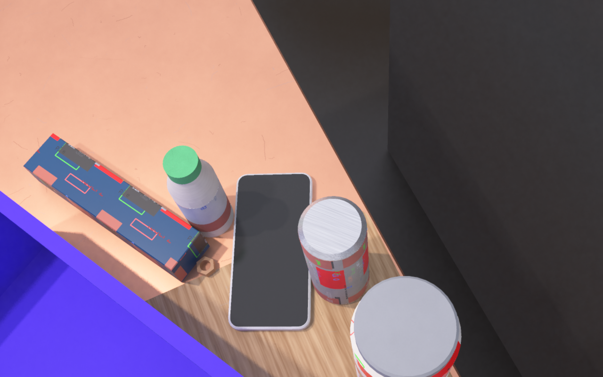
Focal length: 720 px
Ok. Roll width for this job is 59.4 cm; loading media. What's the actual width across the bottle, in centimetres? ~4.2 cm
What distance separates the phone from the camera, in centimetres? ~67.8 cm
